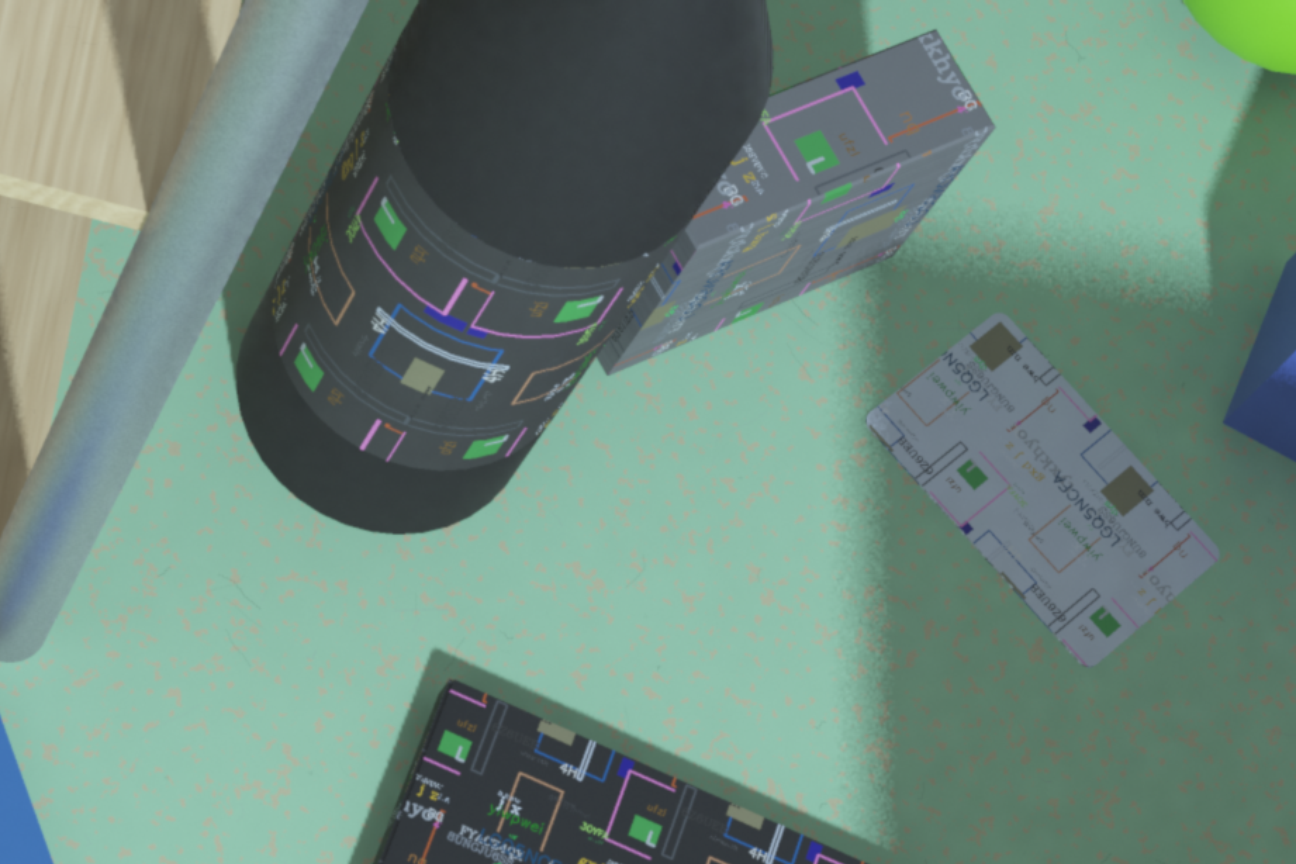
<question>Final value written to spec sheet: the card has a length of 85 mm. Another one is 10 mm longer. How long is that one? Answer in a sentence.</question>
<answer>Going by the figure you gave, it's 95 mm.</answer>
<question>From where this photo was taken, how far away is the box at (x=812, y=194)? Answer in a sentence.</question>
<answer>It's 1089 mm away.</answer>
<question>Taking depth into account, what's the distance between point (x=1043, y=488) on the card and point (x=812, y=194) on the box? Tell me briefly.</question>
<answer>119 mm</answer>
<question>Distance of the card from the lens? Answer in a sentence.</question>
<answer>It's 1159 mm away.</answer>
